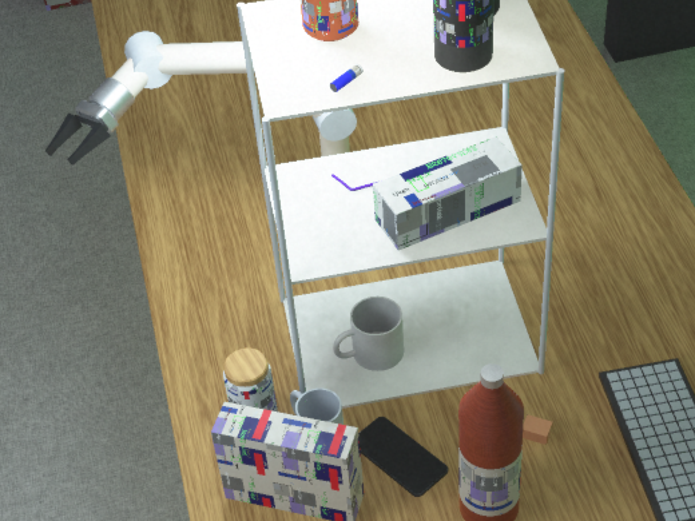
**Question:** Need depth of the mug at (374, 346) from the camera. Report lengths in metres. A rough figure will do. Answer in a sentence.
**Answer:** The camera is separated from the mug at (374, 346) by 2.1 m.

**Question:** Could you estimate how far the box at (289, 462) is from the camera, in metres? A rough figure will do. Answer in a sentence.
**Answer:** In camera coordinates, the box at (289, 462) has a depth of 1.9 m.

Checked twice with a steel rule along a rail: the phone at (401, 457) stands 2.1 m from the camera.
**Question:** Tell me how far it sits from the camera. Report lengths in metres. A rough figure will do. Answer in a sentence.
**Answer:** The range from the camera to the phone at (401, 457) is 2.1 m.

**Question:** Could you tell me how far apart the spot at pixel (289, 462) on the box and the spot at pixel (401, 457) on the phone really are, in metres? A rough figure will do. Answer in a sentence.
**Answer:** A string stretched from the spot at pixel (289, 462) on the box to the spot at pixel (401, 457) on the phone would measure 0.2 m.

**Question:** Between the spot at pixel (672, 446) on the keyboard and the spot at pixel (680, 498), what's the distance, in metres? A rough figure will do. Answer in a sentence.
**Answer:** A straight line from the spot at pixel (672, 446) on the keyboard to the spot at pixel (680, 498) would be 0.1 m long.

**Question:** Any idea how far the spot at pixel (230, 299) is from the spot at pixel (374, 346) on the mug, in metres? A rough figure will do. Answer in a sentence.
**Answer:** Taking depth into account, the spot at pixel (374, 346) on the mug and the spot at pixel (230, 299) are 0.3 m apart.

